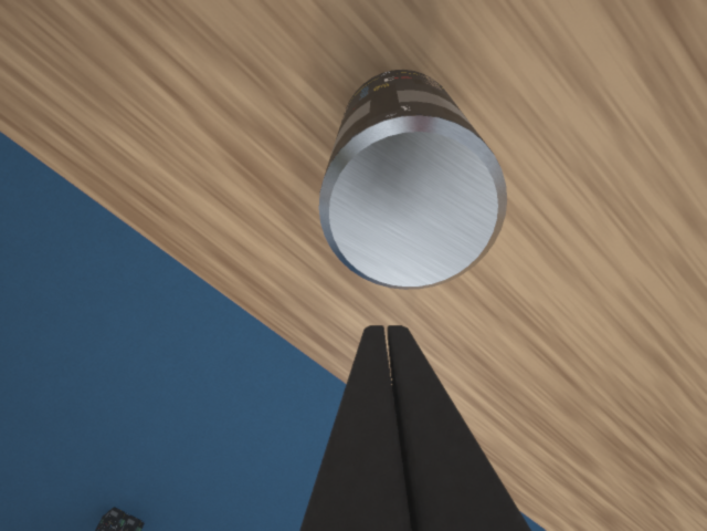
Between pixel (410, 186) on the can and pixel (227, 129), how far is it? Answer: 6.2 inches
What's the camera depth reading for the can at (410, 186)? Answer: 5.9 inches
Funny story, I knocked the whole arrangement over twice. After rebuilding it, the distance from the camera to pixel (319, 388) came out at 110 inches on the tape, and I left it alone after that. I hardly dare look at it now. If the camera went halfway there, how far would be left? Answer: 55 inches
